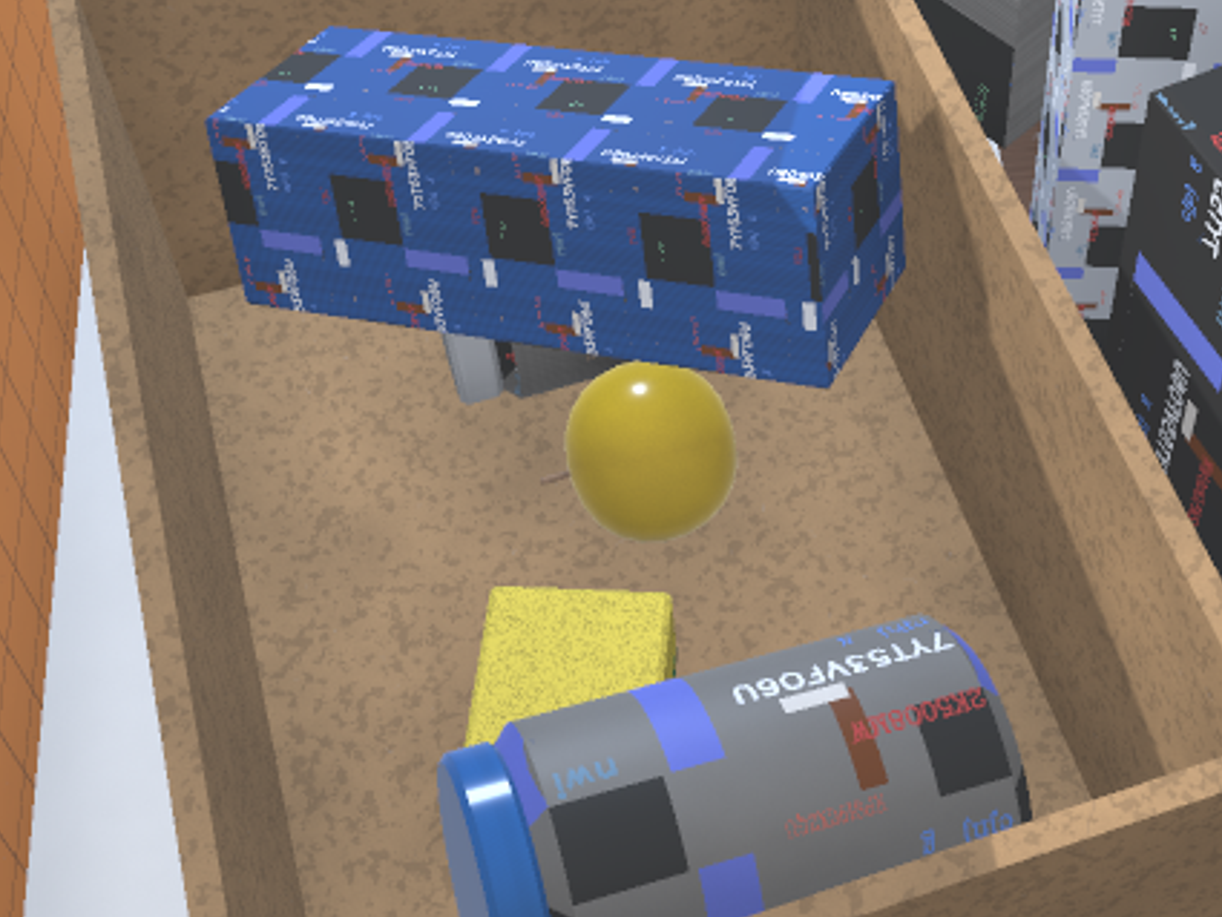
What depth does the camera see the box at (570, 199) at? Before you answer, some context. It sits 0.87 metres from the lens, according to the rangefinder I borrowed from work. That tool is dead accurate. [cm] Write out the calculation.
Depth = 87.0 cm (as stated)
Answer: 87.0 cm
